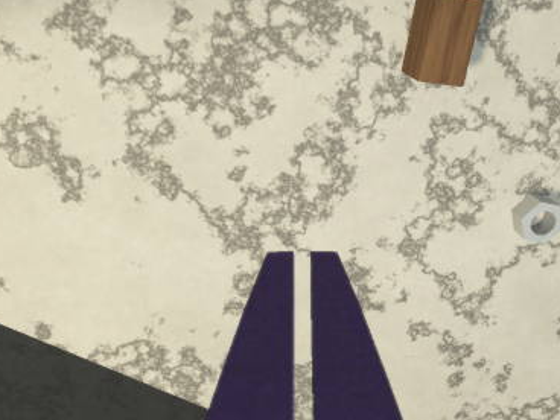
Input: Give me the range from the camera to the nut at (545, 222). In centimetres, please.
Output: ~53.1 cm
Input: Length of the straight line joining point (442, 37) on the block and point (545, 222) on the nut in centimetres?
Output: ~22.4 cm
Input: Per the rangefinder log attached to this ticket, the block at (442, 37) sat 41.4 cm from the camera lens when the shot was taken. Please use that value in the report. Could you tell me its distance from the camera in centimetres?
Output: 41.4 cm
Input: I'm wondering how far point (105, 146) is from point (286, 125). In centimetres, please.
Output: ~14.9 cm
